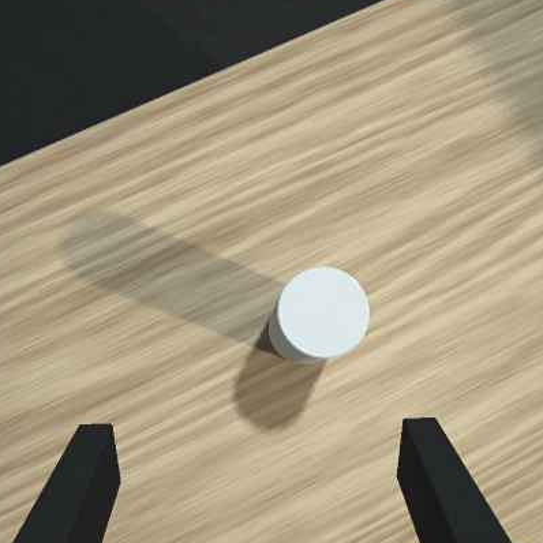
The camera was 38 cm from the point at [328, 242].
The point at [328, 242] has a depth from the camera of 38 cm.
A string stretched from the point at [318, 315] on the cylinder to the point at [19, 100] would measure 121 cm.
